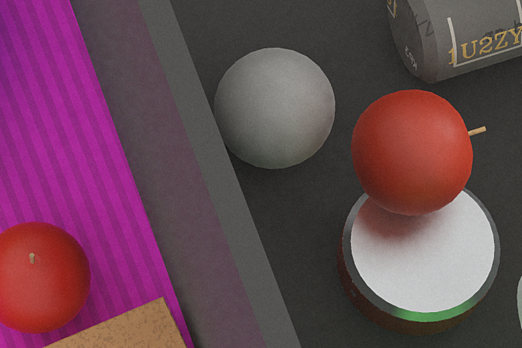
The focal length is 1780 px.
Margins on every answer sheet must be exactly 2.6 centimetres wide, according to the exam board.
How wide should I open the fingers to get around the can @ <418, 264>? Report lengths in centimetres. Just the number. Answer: 8.6
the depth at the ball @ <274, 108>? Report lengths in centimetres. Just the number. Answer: 94.8
